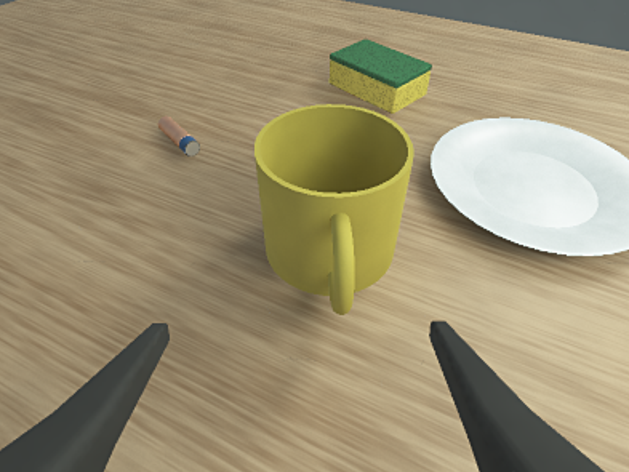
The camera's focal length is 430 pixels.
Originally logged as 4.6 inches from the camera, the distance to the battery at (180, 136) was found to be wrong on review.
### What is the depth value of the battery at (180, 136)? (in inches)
14.1 inches

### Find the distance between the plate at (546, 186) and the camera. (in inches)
13 inches

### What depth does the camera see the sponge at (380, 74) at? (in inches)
15.6 inches

